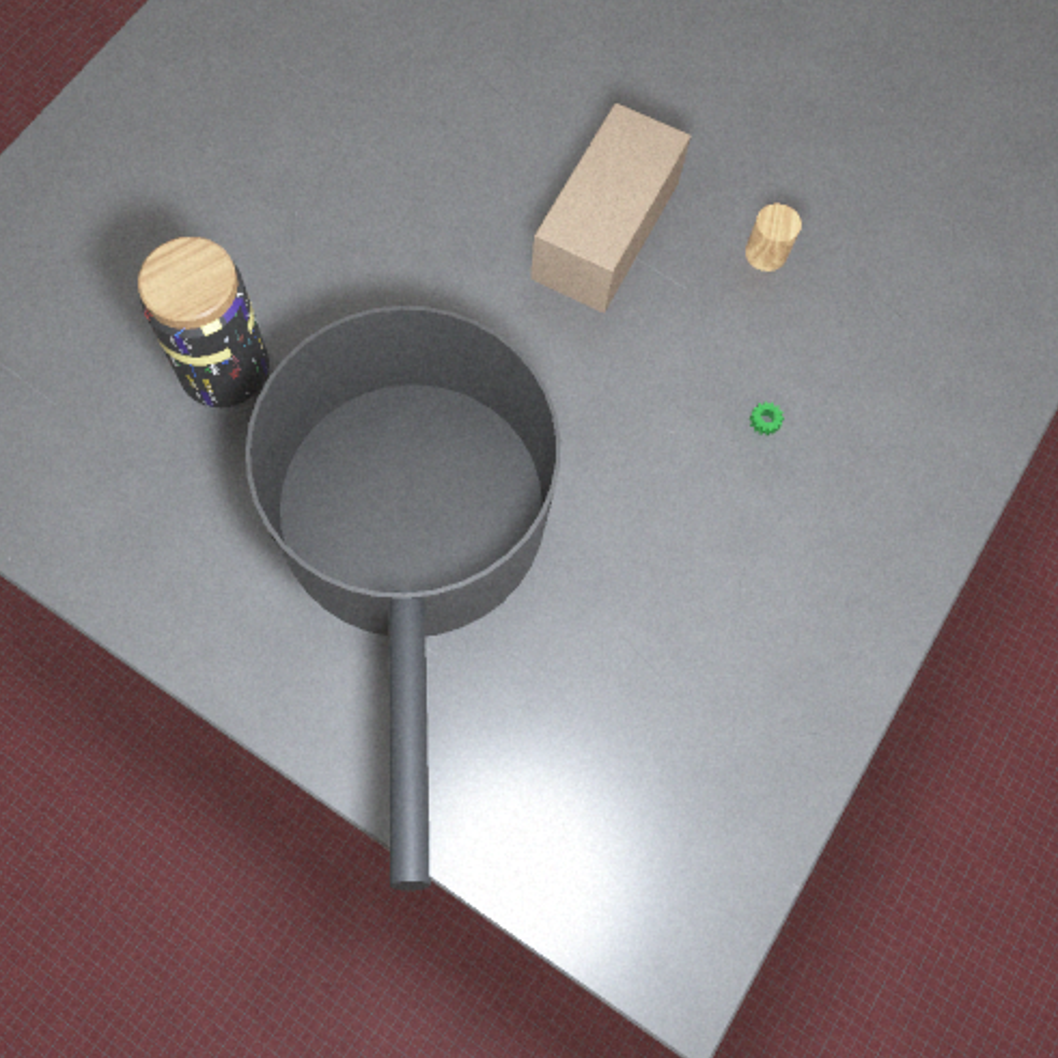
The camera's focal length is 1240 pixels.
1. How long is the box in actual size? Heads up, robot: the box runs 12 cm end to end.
12 cm
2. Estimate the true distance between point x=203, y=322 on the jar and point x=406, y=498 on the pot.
roughly 15.9 cm
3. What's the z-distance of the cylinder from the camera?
roughly 75.3 cm
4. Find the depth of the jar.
roughly 65.5 cm
